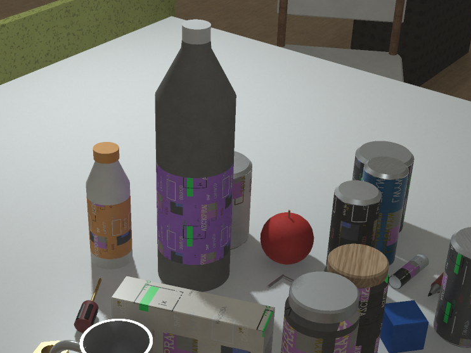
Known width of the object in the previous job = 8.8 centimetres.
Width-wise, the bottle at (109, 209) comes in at 5 centimetres.
